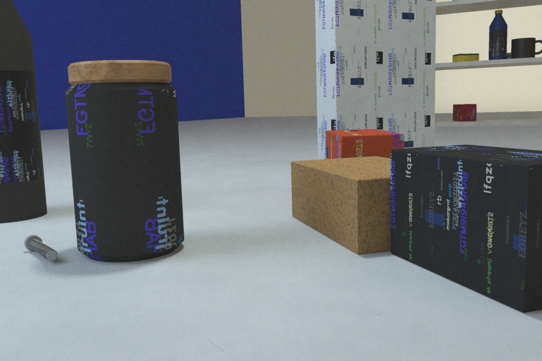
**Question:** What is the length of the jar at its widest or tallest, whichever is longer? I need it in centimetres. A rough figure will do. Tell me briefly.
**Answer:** Roughly 14 centimeters.

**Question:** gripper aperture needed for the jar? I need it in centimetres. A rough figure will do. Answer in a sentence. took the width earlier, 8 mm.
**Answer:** Roughly 8 centimeters. The 8 mm figure must have the wrong number or unit.

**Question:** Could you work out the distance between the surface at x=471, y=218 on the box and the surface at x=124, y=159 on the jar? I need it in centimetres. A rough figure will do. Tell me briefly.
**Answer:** About 23 centimeters.

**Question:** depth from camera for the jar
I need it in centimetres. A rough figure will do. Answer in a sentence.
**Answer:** The depth is 38 centimeters.

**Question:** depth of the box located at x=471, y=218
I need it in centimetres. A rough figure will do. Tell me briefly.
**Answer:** 31 centimeters, roughly.

